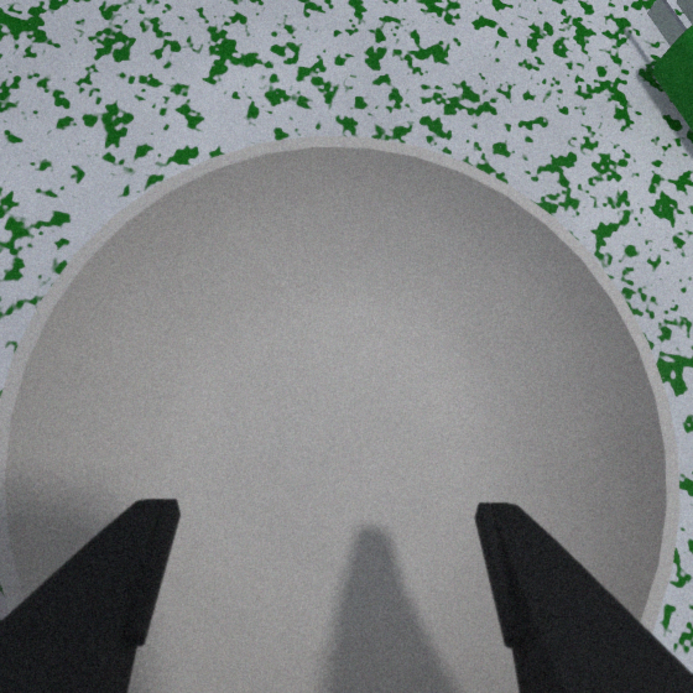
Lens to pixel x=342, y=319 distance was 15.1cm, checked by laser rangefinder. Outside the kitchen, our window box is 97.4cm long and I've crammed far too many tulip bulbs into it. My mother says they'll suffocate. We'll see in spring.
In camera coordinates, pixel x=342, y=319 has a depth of 15.1cm.
